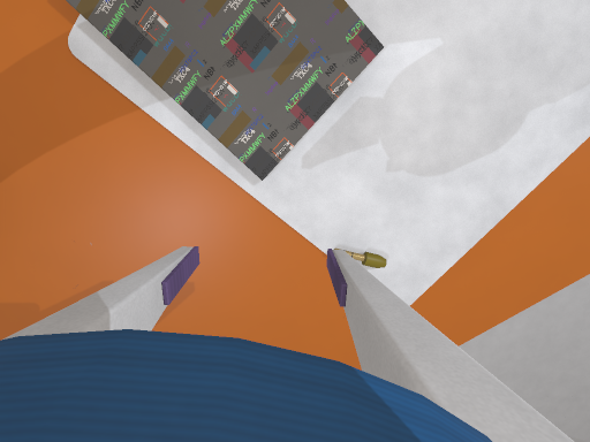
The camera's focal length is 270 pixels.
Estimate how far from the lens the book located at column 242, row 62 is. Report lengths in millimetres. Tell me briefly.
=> Its depth is about 206 millimeters.
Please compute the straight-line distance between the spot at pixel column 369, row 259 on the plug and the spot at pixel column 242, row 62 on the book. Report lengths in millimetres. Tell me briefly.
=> I'd say 195 millimeters.
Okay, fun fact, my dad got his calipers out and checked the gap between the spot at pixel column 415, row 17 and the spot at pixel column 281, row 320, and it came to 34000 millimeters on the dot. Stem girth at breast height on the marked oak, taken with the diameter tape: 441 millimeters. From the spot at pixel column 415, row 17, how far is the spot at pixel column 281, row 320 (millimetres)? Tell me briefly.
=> It looks closer to 291 millimeters, so I'd double-check that 34000 millimeters.
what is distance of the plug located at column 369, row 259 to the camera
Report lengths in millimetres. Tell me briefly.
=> The depth is 248 millimeters.
